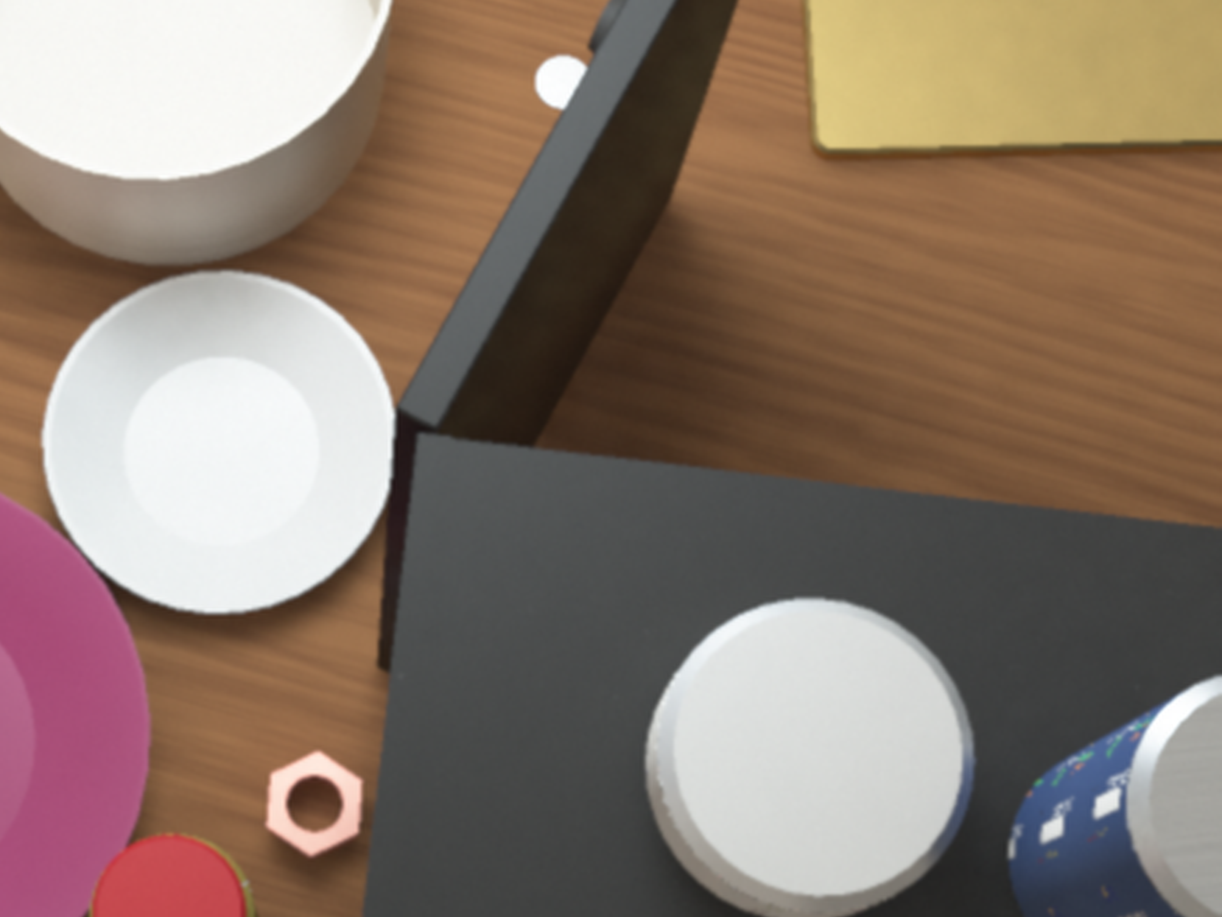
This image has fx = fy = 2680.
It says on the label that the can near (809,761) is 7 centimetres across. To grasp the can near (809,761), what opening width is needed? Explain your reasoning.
Actual size = 7.0 cm (your figure)
Answer: 7.0 cm
